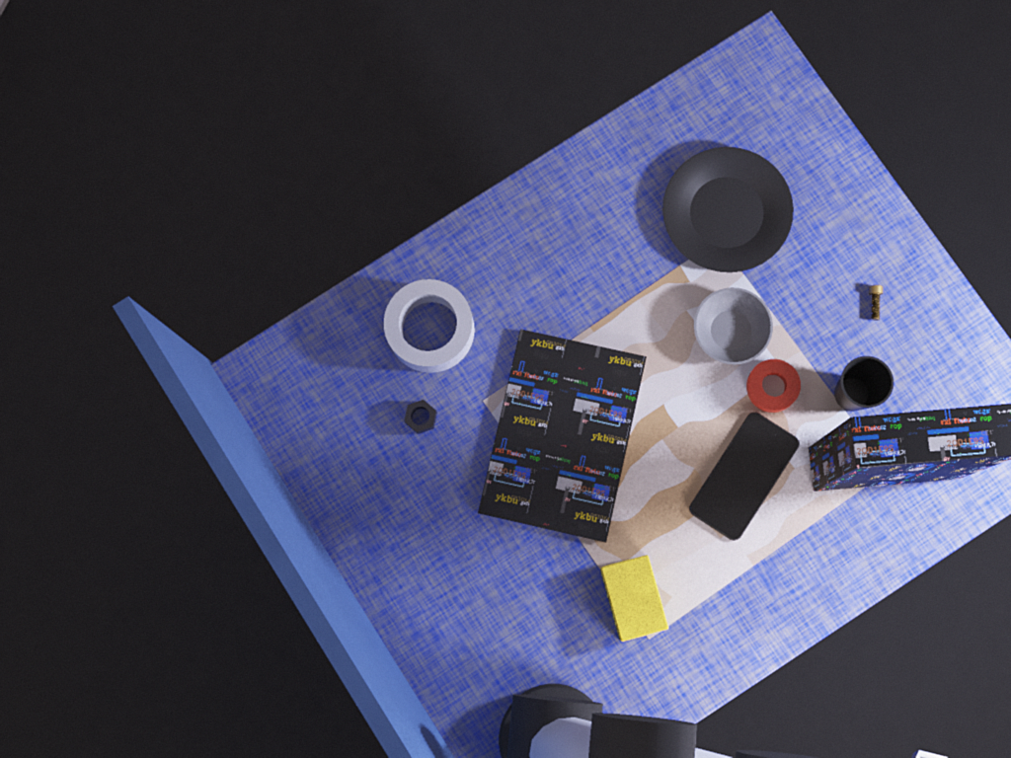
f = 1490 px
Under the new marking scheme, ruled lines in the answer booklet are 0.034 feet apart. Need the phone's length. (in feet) 0.5 feet
